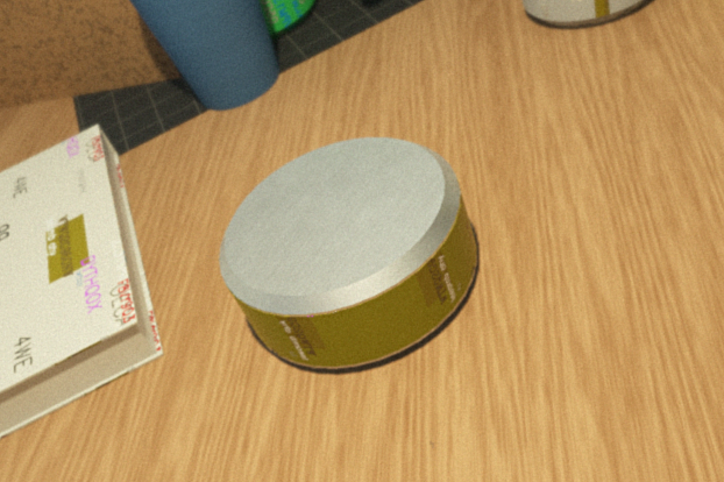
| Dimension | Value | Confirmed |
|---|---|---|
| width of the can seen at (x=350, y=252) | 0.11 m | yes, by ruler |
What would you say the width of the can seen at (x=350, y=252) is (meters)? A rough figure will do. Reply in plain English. 0.11 m wide.
